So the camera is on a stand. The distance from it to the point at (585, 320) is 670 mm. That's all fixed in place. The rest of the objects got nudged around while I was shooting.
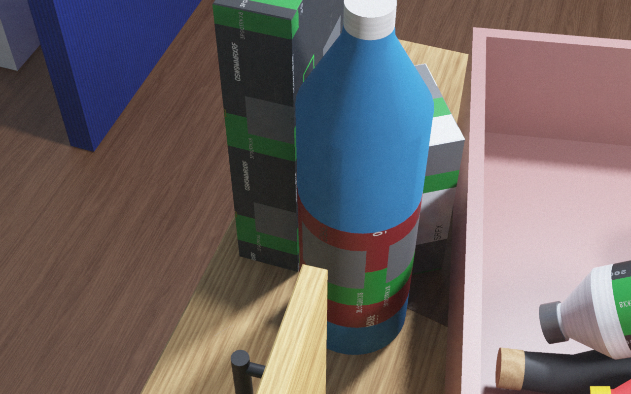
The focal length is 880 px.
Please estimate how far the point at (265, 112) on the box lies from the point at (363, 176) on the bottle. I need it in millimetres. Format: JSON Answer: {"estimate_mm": 124}
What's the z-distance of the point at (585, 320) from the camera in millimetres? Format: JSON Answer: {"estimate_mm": 670}
